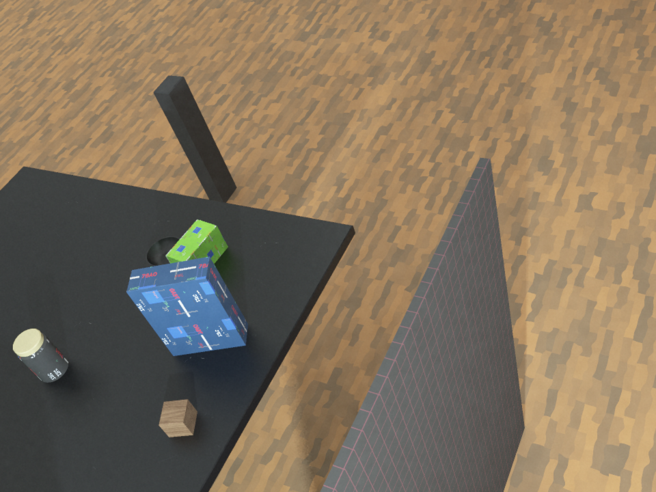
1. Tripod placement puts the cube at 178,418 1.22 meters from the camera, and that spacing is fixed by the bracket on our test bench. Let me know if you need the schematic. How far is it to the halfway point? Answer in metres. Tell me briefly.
Going by the figure you gave, it's 0.61 meters.
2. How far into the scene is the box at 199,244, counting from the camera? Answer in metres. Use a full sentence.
Along the camera's viewing axis, the box at 199,244 is 1.46 meters out.
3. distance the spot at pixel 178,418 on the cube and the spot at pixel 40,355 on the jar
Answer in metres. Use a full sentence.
Between the spot at pixel 178,418 on the cube and the spot at pixel 40,355 on the jar, the distance is 0.32 meters.
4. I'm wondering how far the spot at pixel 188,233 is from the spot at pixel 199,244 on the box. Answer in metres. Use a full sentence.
The vector from the spot at pixel 199,244 on the box to the spot at pixel 188,233 has a length of 0.05 meters.
